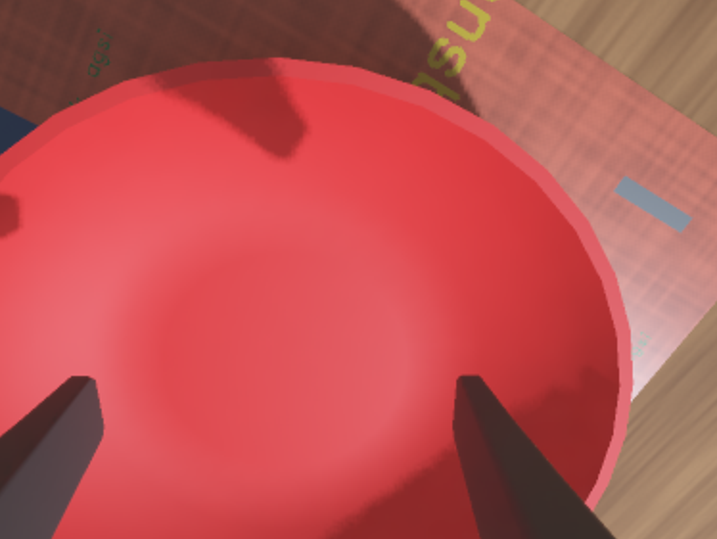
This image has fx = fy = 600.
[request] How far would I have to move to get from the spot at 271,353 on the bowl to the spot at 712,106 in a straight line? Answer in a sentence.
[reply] It comes to 12.5 centimetres.
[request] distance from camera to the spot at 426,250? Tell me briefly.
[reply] Looks like 14.8 centimetres.
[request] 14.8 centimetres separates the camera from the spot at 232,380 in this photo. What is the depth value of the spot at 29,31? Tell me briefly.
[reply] 12 centimetres from the camera.
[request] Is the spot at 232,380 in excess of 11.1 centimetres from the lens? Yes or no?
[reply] yes
